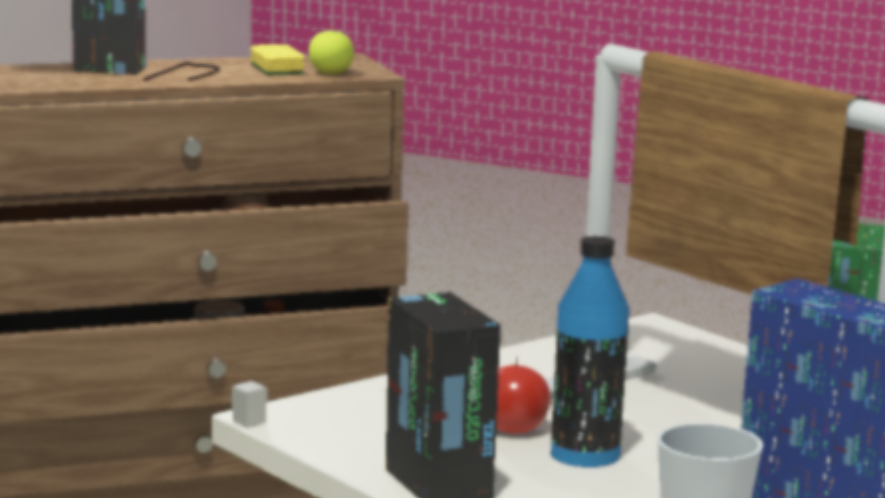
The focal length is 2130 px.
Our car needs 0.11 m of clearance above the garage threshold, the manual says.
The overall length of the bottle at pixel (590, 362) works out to 0.21 m.
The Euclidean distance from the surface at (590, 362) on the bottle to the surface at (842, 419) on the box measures 0.26 m.
